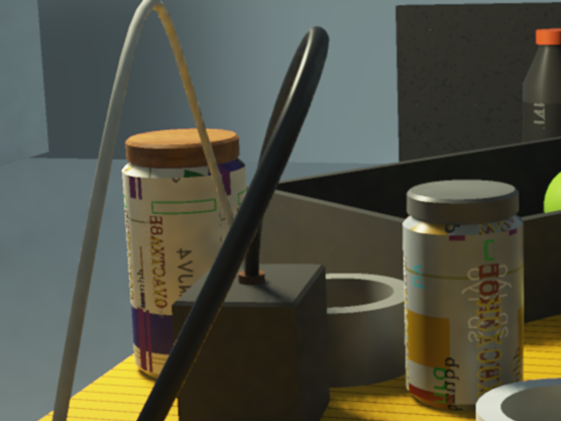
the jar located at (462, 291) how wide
About 2.7 in across.

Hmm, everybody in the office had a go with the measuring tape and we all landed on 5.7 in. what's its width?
5.7 in wide.

